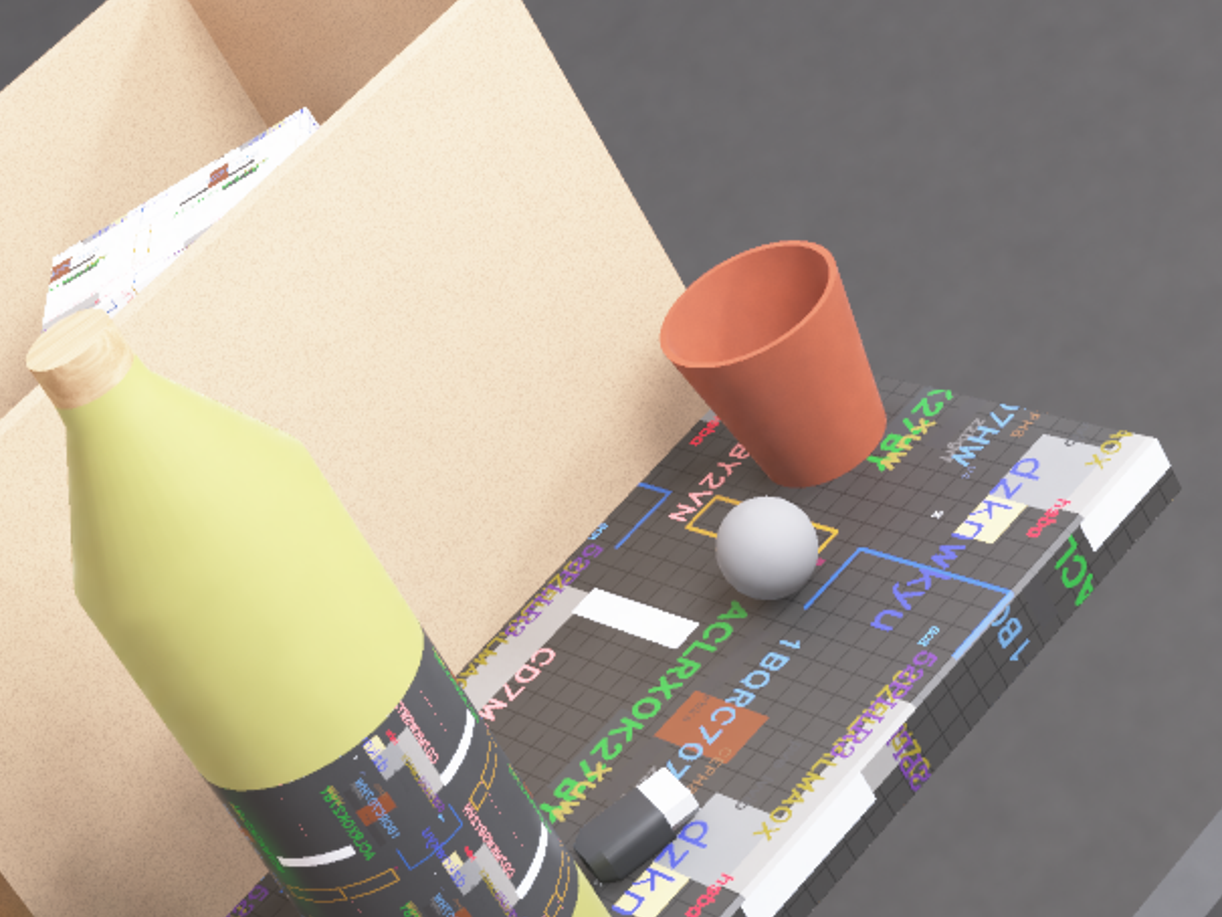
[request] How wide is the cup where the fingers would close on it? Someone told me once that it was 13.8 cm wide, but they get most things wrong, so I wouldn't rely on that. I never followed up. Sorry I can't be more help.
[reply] I'd say 6.8 cm.
